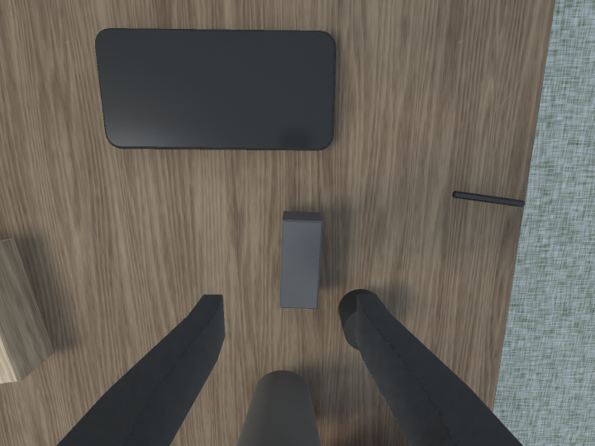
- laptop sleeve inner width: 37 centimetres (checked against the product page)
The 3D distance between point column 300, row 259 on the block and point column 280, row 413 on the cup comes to 11 centimetres.
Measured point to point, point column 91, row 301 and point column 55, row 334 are 4 centimetres apart.
